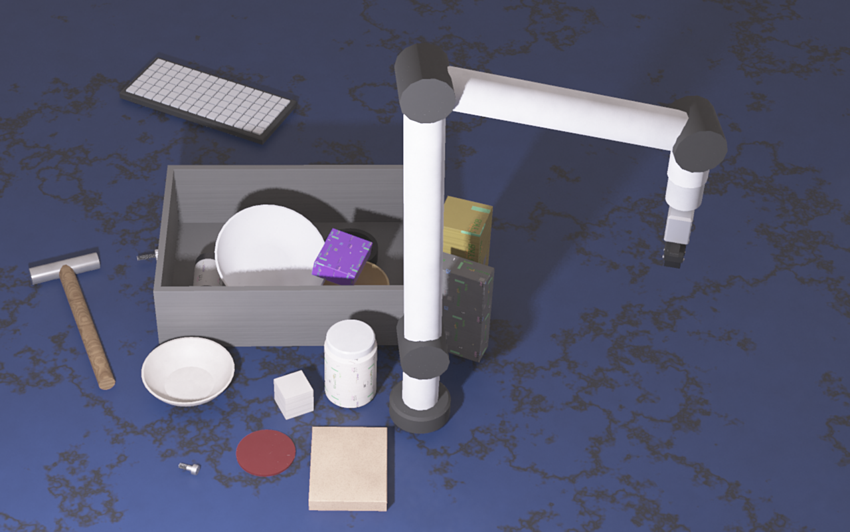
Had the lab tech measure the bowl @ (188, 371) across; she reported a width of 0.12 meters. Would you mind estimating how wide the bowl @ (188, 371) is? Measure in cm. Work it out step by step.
Physical size = 12.0 cm (as stated)
There's nothing to calculate: the width is 12.0 cm.
